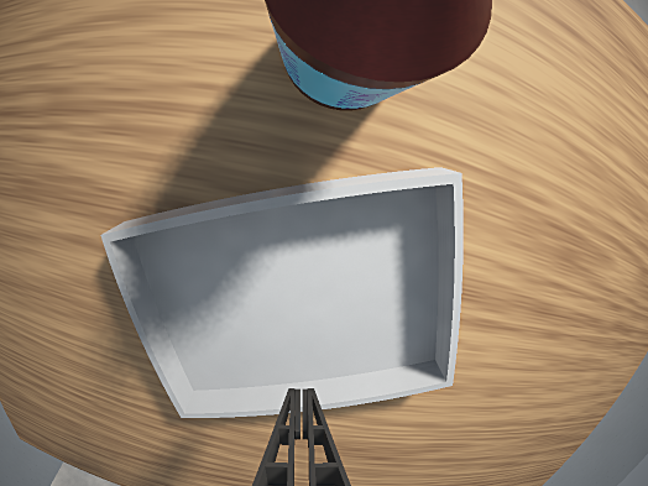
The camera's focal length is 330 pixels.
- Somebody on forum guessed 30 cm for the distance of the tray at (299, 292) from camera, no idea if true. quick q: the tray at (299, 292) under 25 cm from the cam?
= yes
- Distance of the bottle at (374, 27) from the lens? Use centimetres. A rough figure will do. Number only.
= 6
